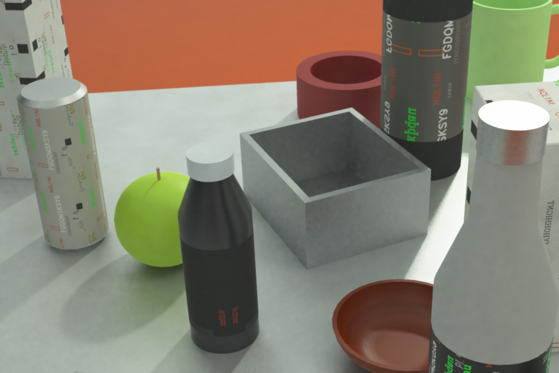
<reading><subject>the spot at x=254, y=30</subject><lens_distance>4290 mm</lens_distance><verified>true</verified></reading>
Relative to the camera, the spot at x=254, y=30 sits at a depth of 4290 mm.
